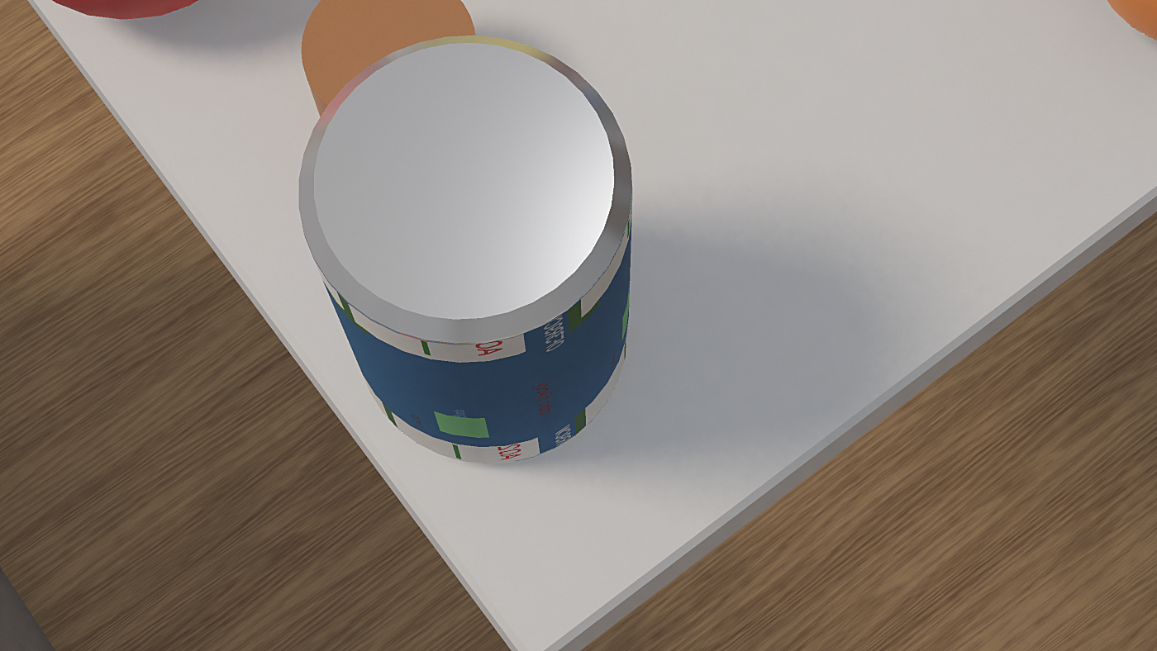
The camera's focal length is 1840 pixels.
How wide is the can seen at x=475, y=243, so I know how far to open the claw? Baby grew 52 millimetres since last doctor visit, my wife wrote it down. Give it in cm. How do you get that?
Depth ≈ 40.7 cm
Opposite edges: (334, 308), (631, 183)
Span in pixels = sqrt((631 - 334)^2 + (308 - 183)^2) = 322 px
True span = depth * span in pixels / focal length = 40.7 * 322 / 1840 = 7.1 cm
